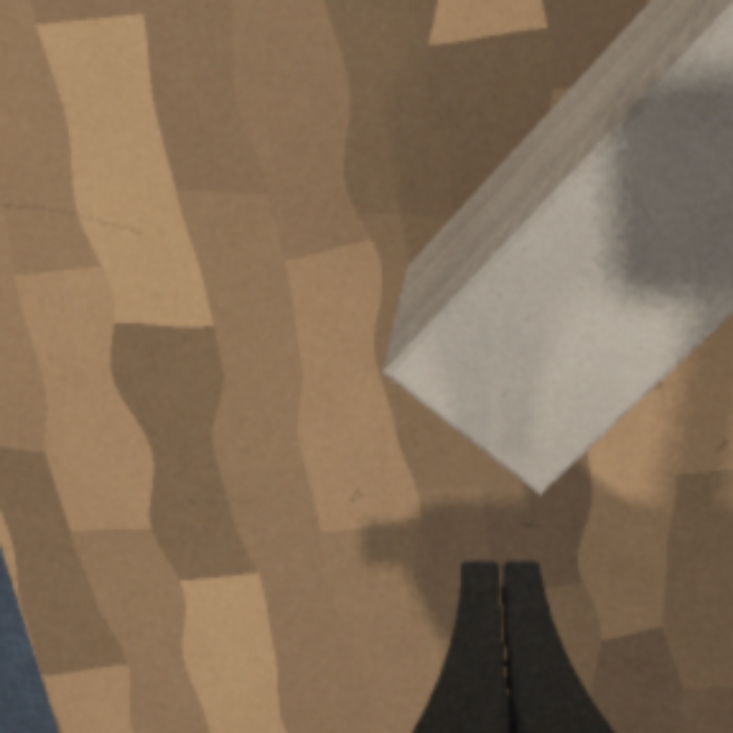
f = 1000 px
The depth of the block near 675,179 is 16.7 cm.
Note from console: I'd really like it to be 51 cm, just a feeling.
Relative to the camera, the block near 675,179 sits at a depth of 16.7 cm.
